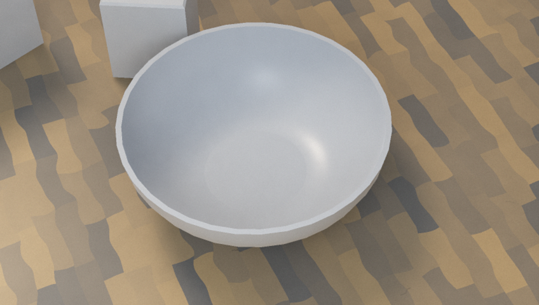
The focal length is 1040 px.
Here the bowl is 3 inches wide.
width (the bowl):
3 inches
